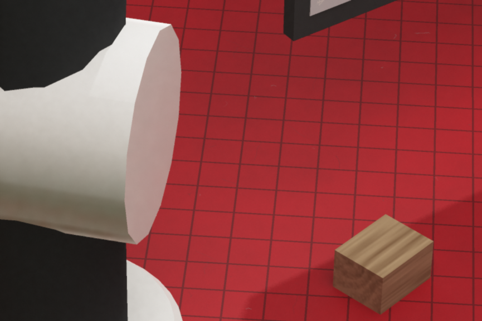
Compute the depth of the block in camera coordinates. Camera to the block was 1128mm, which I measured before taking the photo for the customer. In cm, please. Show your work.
Depth = 112.8 cm (your figure)
So the depth is 112.8 cm.
